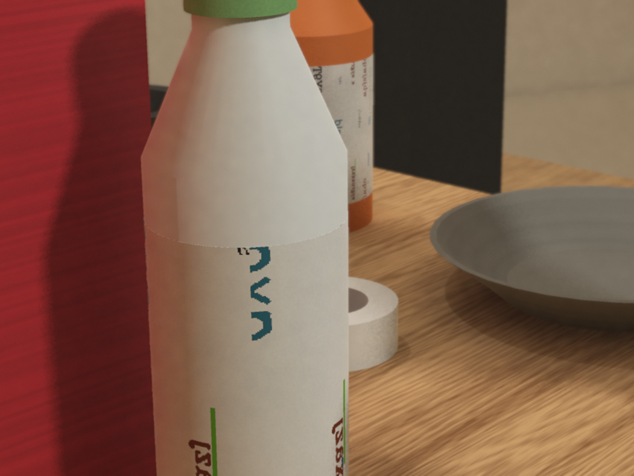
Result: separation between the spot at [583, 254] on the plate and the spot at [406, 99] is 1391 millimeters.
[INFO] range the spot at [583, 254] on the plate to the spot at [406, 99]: 1391 millimeters
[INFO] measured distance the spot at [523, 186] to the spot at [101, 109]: 2788 millimeters
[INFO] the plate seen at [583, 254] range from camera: 799 millimeters
